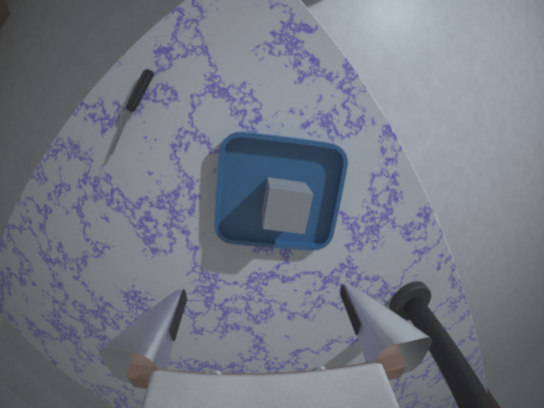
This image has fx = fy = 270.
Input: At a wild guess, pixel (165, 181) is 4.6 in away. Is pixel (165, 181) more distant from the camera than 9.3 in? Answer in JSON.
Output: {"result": true}
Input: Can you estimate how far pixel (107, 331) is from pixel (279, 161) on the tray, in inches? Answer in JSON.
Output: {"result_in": 19.6}
